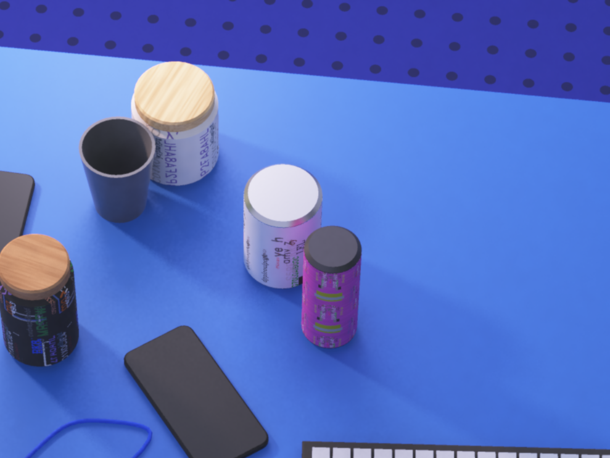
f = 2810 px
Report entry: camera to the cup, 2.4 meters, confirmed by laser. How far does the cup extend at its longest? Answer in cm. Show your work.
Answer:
Depth ≈ 240.0 cm (from the question)
Edges: (108, 117), (136, 216)
Size in the image = √((136 - 108)² + (216 - 117)²) = 103 px
Real size = depth × size in the image / focal length = 240.0 × 103 / 2810 = 8.8 cm
